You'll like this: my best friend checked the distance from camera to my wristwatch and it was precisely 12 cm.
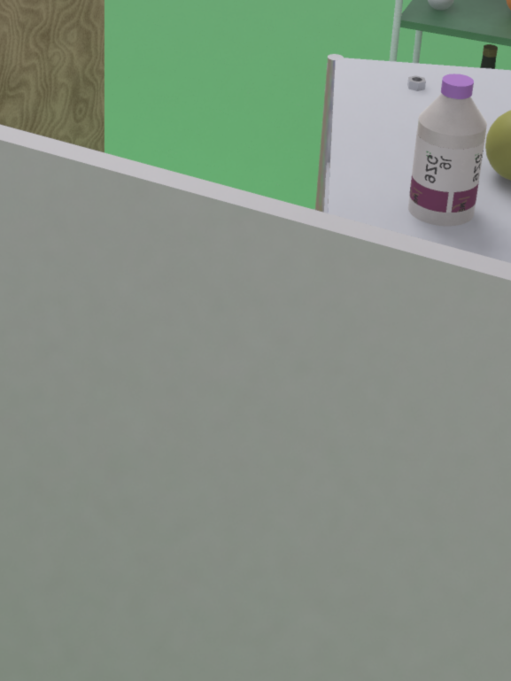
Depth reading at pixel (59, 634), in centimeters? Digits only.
125.4
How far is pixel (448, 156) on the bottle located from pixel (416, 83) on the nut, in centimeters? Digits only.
33.3
